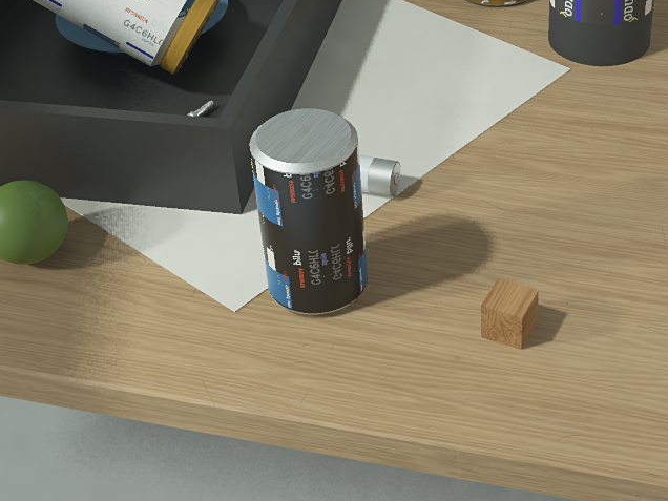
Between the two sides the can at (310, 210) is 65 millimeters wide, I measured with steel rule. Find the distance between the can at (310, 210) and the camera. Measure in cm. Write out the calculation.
Actual size = 6.5 cm (your figure)
Opposite edges: (258, 217), (363, 205)
Size in pixels = √((363 - 258)² + (217 - 205)²) = 106 px
Focal length ≈ 1280 px
Distance = focal length · actual size / size in pixels = 1280 · 6.5 / 106 = 78.5 cm
